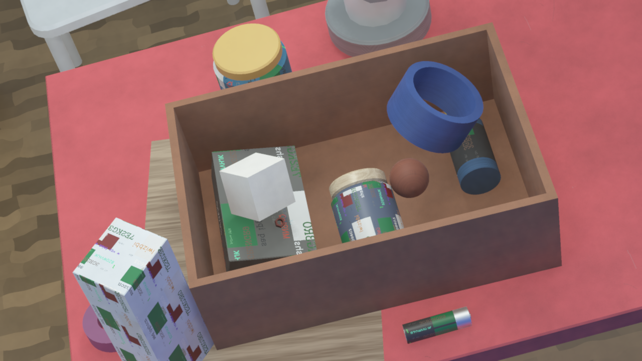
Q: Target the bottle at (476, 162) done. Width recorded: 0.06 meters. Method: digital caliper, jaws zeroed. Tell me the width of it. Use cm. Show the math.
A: Physical size = 6.0 cm, as given
No estimate is needed, so the answer is 6.0 cm.
